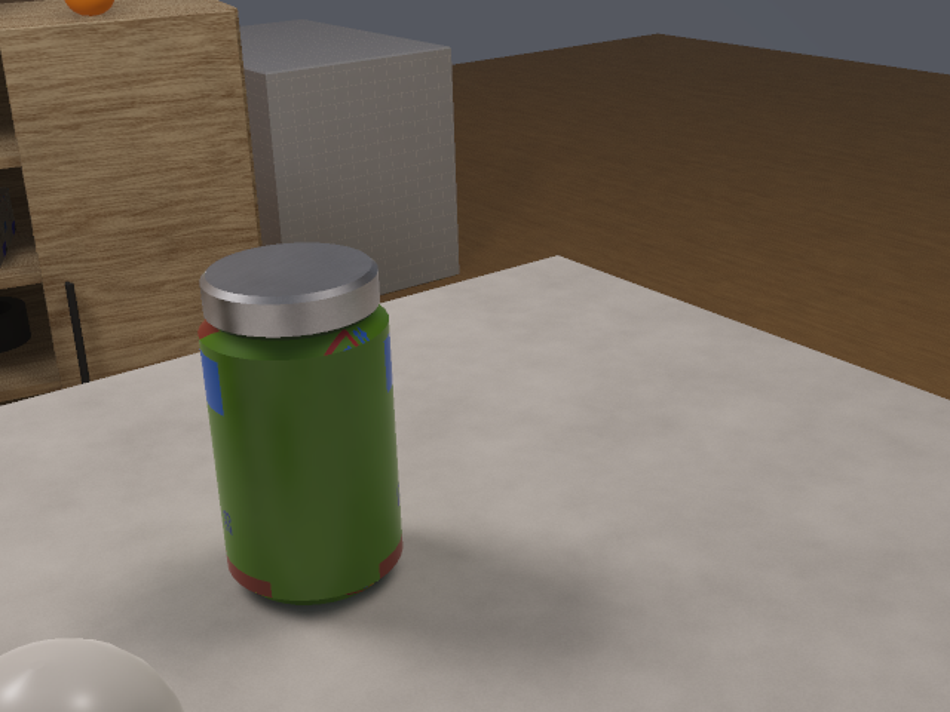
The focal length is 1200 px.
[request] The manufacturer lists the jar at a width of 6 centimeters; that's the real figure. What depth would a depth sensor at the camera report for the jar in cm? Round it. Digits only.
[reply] 38
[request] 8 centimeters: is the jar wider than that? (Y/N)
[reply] N.
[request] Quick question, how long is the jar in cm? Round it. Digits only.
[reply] 12
